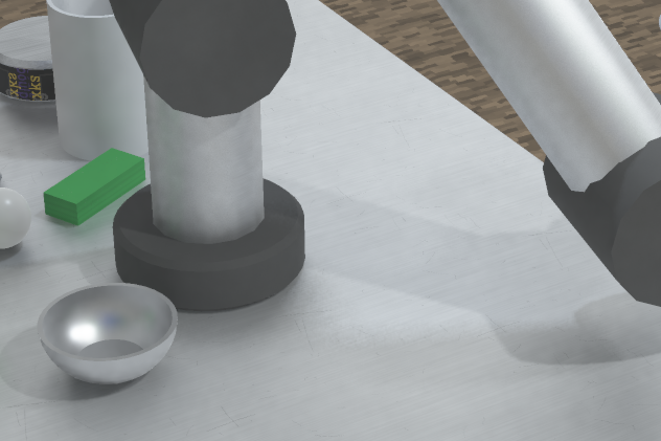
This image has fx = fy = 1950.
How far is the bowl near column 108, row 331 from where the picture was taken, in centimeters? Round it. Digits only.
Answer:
116
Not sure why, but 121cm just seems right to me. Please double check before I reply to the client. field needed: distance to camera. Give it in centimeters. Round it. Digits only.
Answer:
116
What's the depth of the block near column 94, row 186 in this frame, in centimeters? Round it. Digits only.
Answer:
128
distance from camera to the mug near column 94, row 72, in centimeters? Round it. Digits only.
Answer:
131
